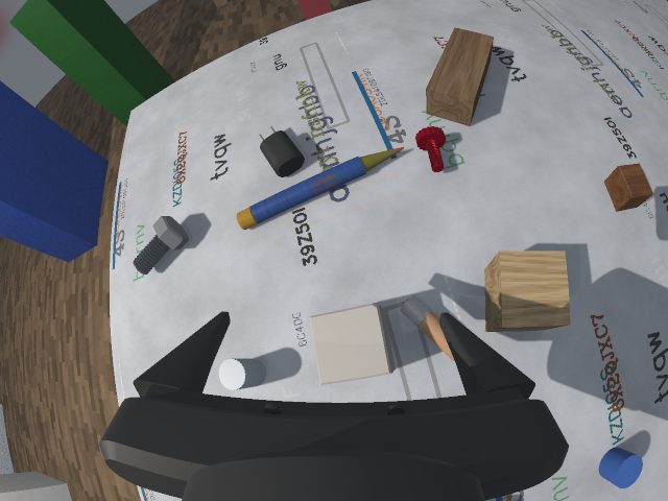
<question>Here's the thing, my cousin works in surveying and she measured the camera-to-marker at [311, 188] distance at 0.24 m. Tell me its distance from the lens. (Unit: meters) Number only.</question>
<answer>0.24</answer>
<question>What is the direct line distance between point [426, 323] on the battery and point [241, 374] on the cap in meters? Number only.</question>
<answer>0.124</answer>
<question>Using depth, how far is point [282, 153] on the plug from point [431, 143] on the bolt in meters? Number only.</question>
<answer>0.119</answer>
